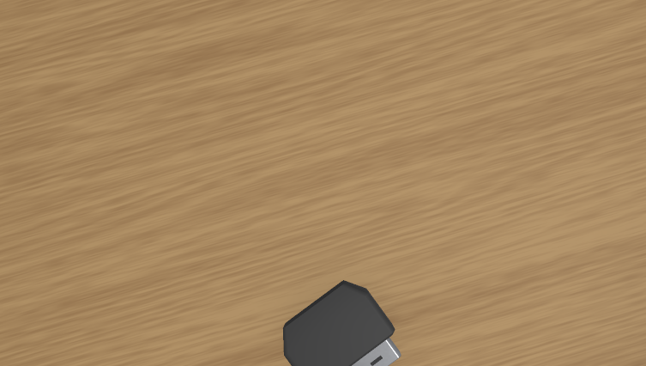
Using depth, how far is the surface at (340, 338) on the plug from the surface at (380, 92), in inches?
2.9
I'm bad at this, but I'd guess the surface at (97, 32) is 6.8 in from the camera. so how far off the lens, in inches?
7.3
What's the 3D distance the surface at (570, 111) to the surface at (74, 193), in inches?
5.9
